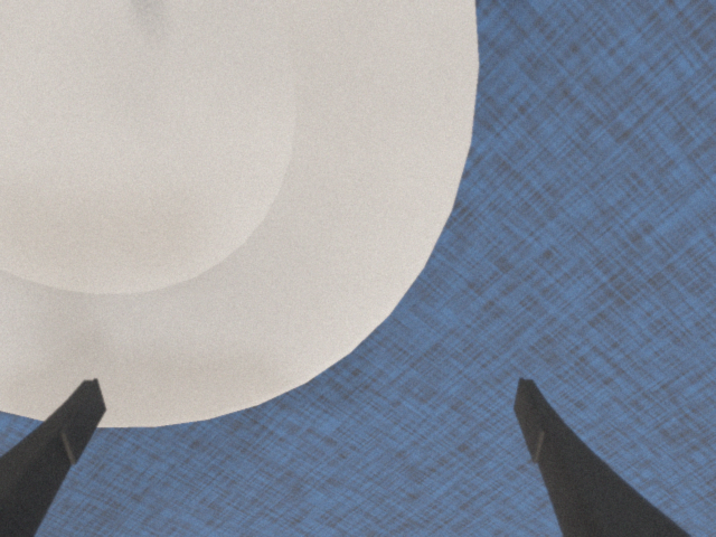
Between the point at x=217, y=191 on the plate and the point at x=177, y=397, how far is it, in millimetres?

83 millimeters

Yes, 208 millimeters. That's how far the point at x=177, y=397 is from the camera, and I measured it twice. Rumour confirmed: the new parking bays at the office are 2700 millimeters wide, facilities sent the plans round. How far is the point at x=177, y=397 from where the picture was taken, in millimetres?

208 millimeters

